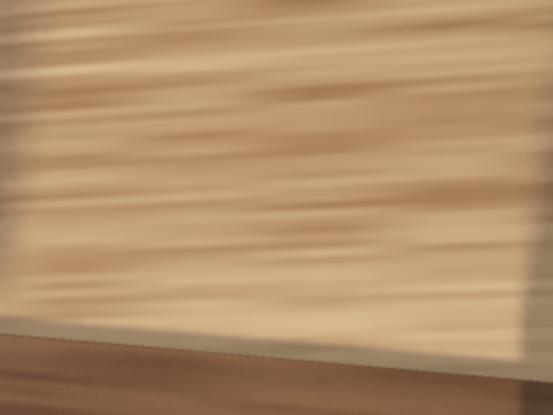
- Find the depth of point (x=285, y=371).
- 15.3 centimeters
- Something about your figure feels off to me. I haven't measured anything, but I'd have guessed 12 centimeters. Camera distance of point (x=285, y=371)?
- 15.3 centimeters
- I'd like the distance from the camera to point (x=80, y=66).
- 16.5 centimeters
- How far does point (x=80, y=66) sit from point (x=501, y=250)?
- 9.9 centimeters
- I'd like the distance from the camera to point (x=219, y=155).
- 16 centimeters
